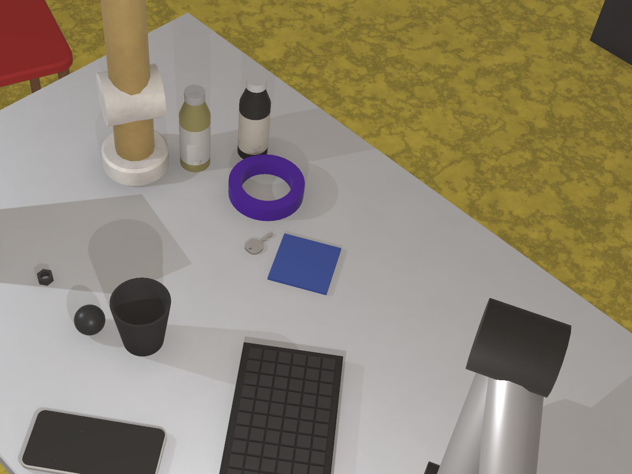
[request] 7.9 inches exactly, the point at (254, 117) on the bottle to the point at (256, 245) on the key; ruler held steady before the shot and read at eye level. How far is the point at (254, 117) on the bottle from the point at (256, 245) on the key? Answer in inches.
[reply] 7.9 inches
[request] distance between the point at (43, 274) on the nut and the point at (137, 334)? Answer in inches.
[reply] About 8.4 inches
